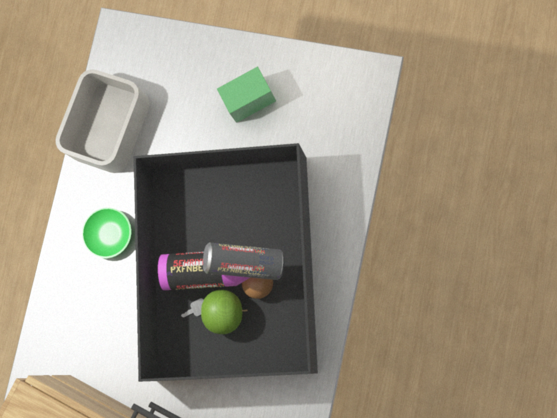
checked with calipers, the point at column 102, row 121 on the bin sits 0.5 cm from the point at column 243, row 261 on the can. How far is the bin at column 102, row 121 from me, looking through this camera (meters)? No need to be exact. 1.9 m
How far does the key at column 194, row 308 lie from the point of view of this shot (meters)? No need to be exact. 1.8 m
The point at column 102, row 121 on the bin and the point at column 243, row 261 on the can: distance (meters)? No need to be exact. That 0.5 cm doesn't fit this picture. I'd estimate 0.5 m.
